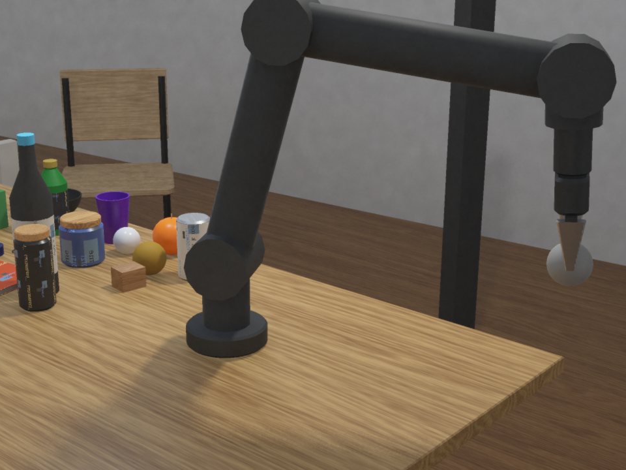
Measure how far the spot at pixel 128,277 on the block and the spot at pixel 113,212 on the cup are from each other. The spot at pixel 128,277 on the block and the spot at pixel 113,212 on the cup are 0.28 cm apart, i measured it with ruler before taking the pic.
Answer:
Roughly 0.28 metres. The 0.28 cm figure must have the wrong number or unit.
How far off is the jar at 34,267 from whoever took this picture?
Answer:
1.69 metres.
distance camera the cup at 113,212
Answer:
2.05 metres.
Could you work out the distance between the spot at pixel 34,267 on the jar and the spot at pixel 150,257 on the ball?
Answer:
0.25 metres.
